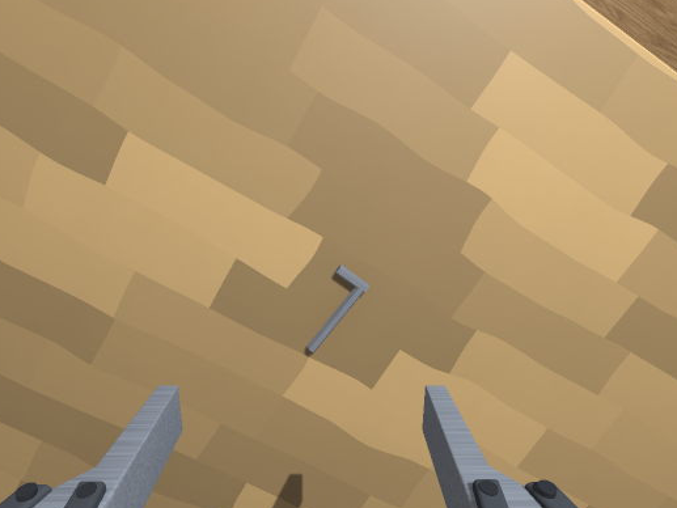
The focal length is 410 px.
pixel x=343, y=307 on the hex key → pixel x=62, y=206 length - 17.3 cm
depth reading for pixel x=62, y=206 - 23.2 cm
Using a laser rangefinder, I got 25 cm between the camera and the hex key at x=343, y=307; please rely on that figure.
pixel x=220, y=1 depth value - 20.7 cm
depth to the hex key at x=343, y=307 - 25 cm
